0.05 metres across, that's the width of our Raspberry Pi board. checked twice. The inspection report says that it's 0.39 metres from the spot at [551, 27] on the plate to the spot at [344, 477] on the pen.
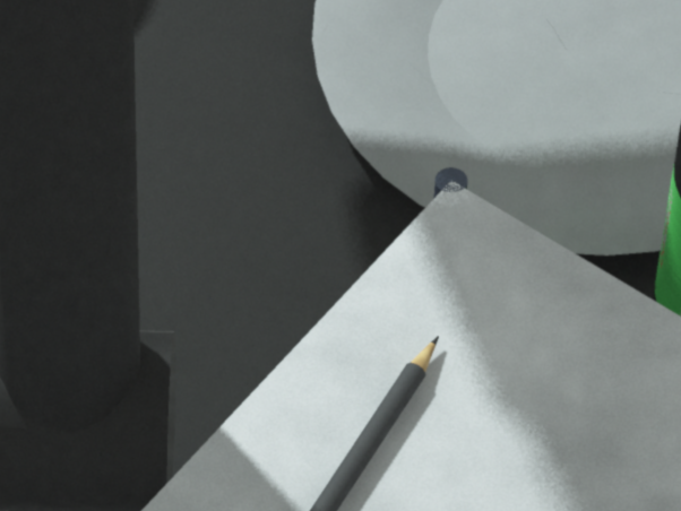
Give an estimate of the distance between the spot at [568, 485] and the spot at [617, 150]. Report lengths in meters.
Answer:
0.32 metres
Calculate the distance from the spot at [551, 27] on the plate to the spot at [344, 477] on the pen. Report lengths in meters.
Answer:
0.39 metres
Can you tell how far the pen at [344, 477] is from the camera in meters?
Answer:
1.24 metres
